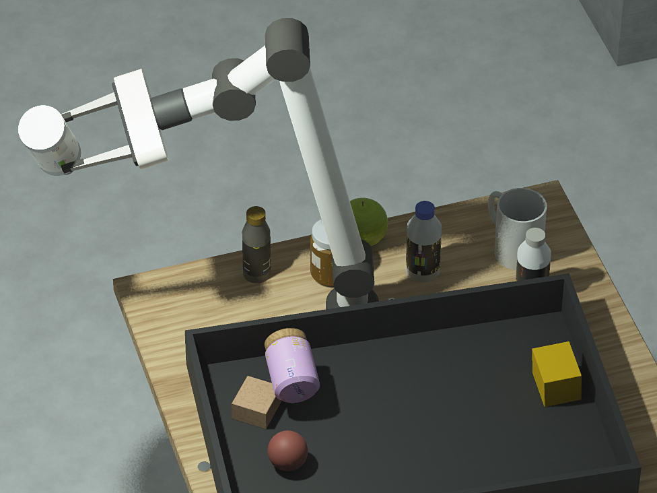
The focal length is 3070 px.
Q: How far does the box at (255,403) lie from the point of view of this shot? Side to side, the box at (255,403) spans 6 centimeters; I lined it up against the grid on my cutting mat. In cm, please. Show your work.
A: Physical size ≈ 6.0 cm, as given
Opposite edges: (237, 393), (274, 413)
Size in pixels = sqrt((274 - 237)^2 + (413 - 393)^2) = 42 px
Distance from the camera = focal length * physical size / size in pixels = 3070 * 6.0 / 42 = 438.6 cm
